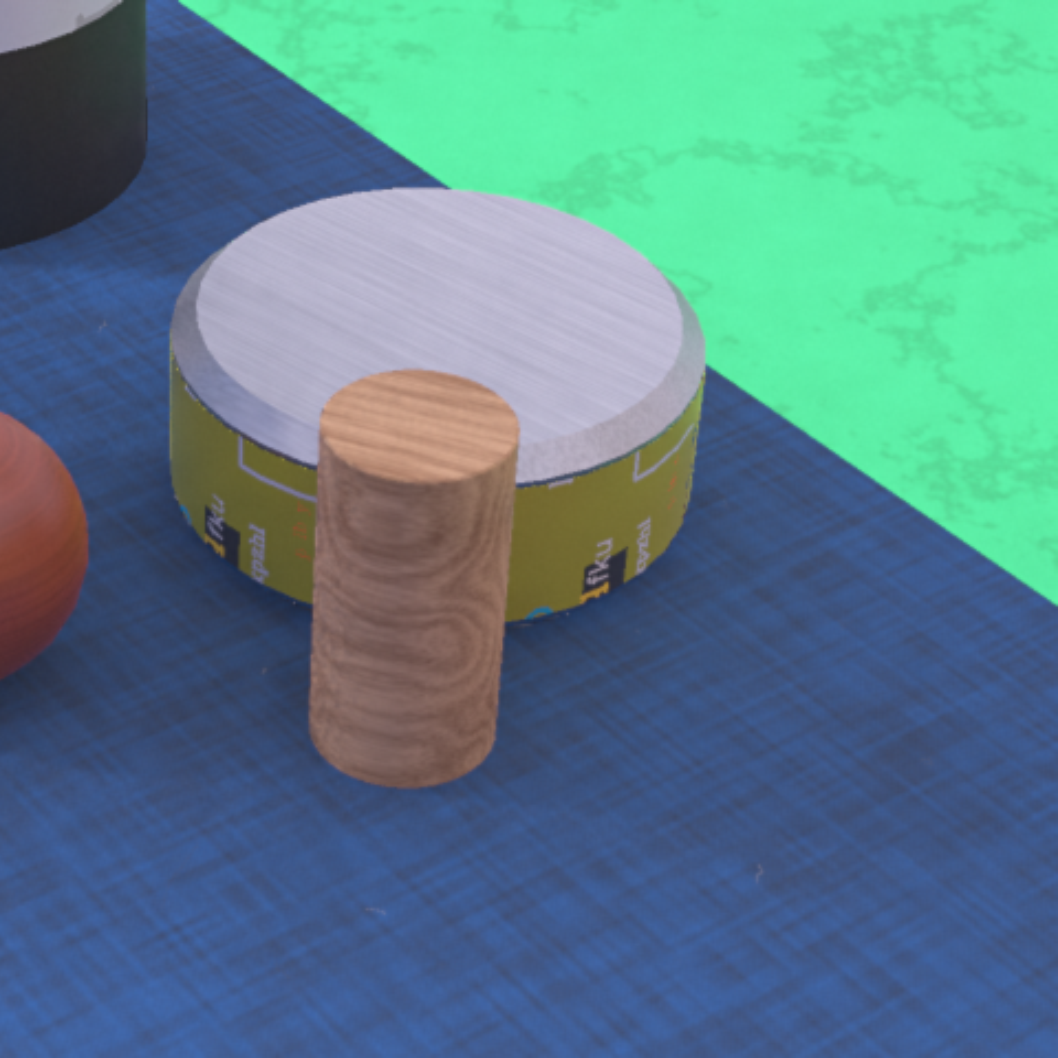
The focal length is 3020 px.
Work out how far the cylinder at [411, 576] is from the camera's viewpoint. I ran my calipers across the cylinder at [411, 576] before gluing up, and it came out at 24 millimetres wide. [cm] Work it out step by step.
Physical size ≈ 2.4 cm (given)
Edges: (316, 572), (505, 585)
Apparent size = √((505 − 316)² + (585 − 572)²) = 189 px
Distance = focal length × physical size ÷ apparent size = 3020 × 2.4 ÷ 189 = 38.3 cm
